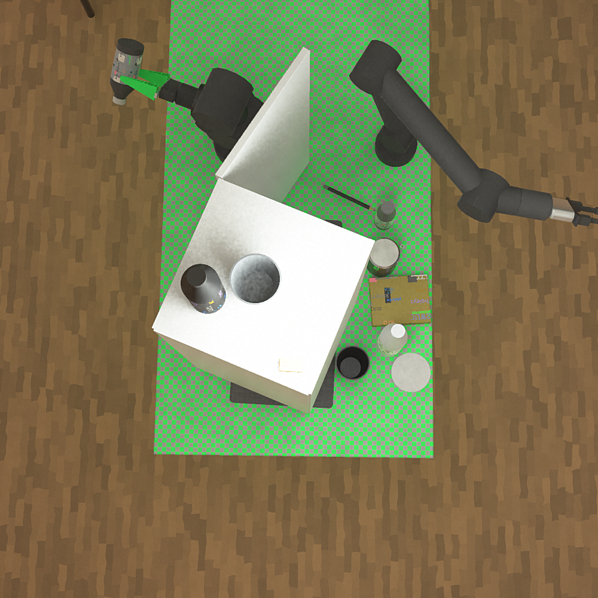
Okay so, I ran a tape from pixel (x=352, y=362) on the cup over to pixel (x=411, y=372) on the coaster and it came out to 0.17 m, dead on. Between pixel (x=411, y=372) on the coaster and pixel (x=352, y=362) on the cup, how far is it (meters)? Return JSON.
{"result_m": 0.17}
